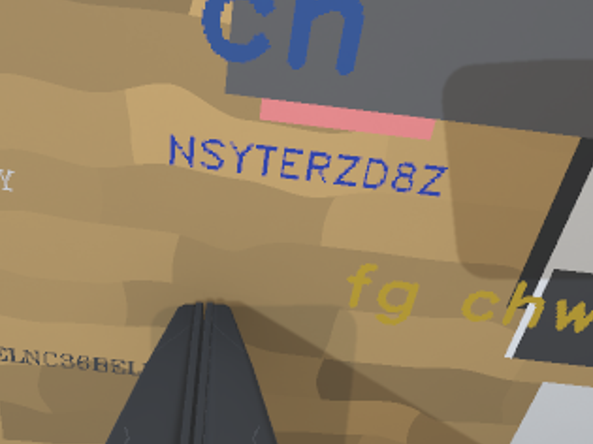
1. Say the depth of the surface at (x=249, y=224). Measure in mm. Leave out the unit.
106
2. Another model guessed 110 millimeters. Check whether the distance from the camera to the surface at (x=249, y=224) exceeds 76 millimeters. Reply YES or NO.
YES
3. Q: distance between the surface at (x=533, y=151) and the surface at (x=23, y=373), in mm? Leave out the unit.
132
